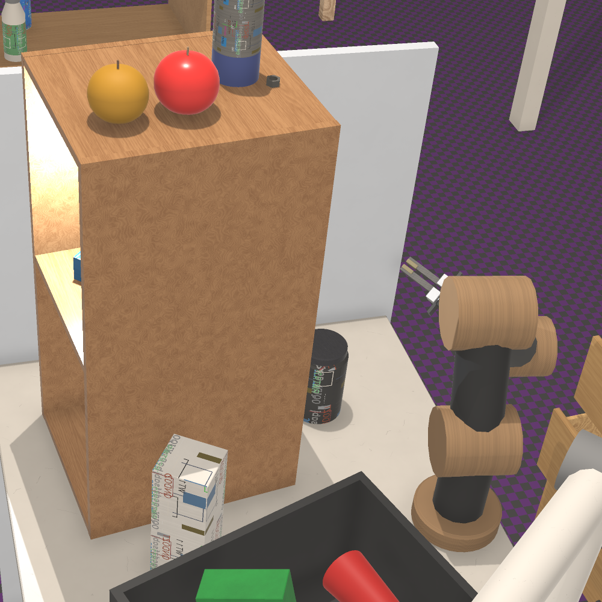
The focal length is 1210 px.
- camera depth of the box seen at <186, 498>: 1.57 meters.
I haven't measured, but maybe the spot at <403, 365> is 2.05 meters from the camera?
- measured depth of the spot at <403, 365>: 2.07 meters.
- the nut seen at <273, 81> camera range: 1.5 meters.
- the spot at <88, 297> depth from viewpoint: 1.45 meters.
